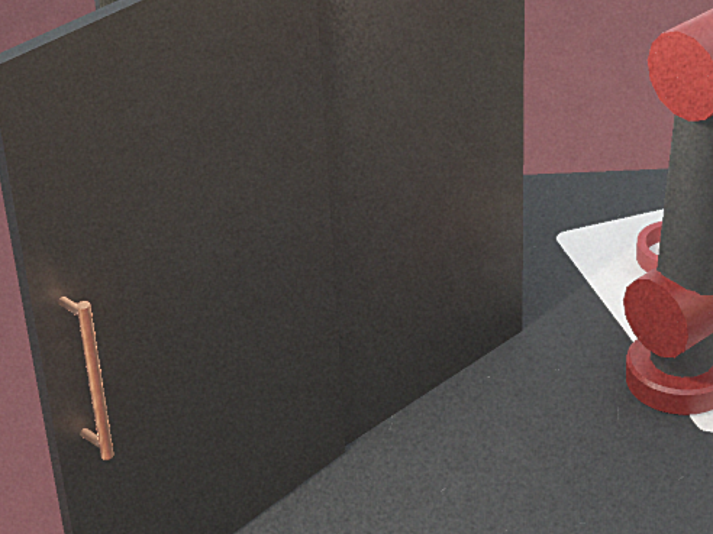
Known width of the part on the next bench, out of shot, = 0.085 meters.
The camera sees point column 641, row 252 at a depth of 2.13 meters.
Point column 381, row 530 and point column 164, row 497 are 0.23 meters apart.
